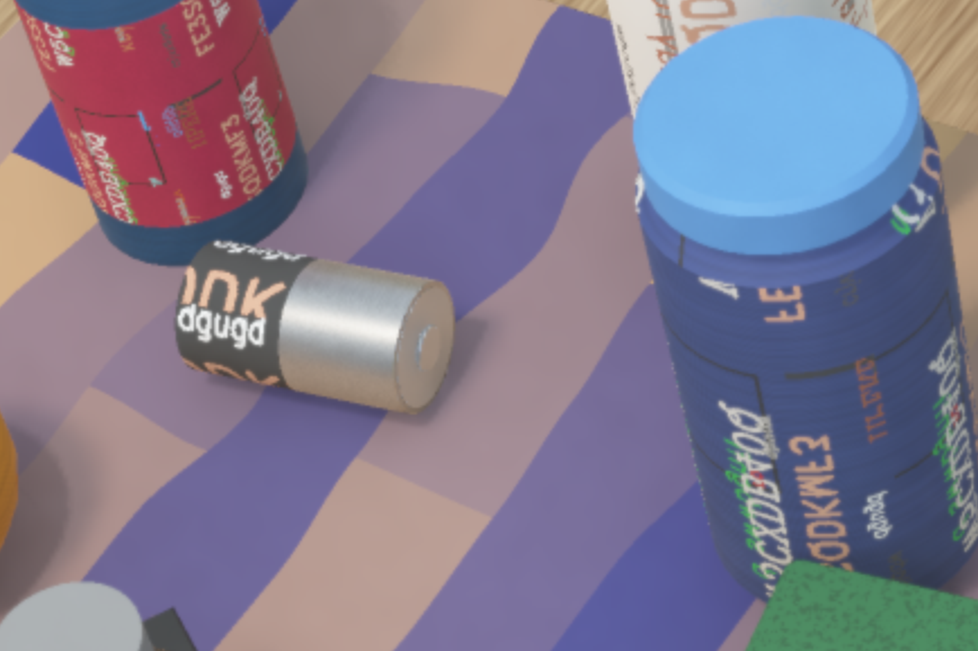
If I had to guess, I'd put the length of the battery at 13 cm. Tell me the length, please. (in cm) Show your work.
Depth ≈ 87.1 cm
Endpoints: (180, 298), (451, 352)
Size in pixels = √((451 − 180)² + (352 − 298)²) = 276 px
Focal length ≈ 3560 px
True size = depth × size in pixels / focal length = 87.1 × 276 / 3560 = 6.8 cm
